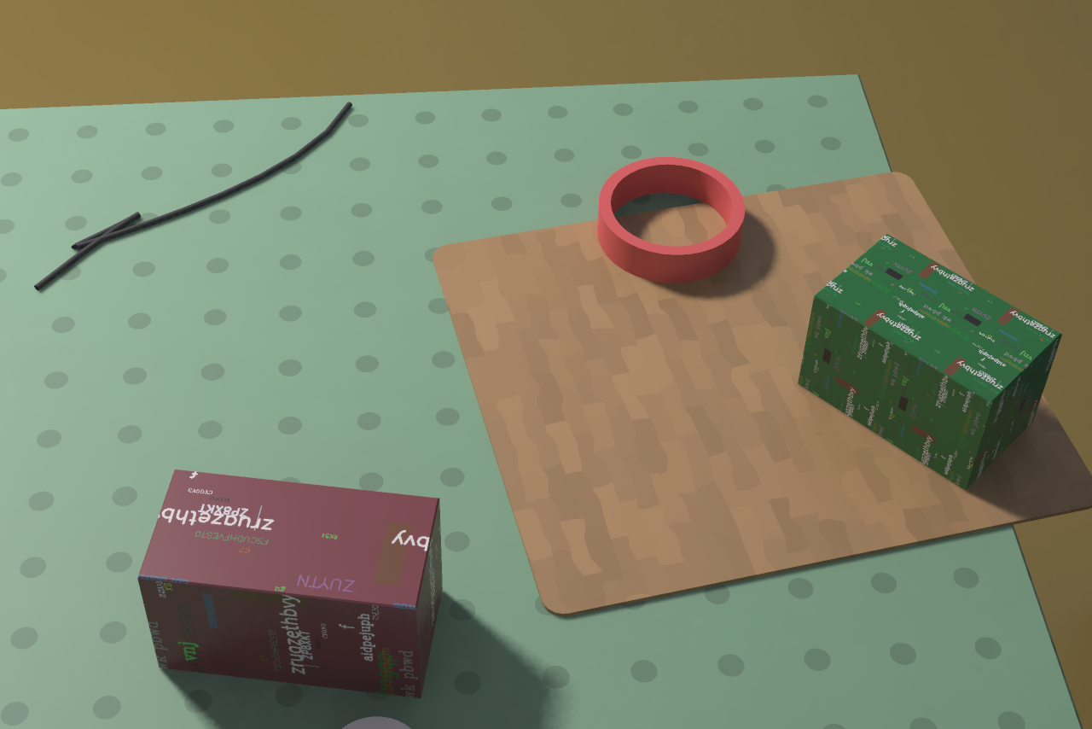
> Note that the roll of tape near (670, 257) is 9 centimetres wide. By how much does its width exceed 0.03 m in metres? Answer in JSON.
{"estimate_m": 0.06}
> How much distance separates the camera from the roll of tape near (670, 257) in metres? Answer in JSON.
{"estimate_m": 1.083}
